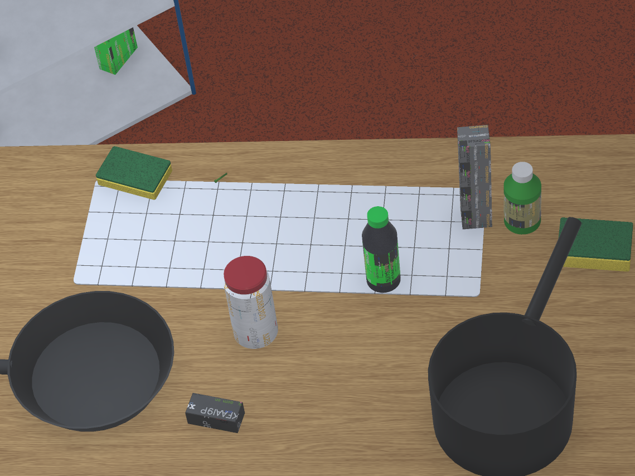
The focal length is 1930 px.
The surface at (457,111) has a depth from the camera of 13.2 ft.
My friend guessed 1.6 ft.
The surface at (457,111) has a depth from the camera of 13.2 ft.
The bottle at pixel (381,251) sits 9.1 ft from the camera.
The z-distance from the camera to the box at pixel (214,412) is 8.9 ft.
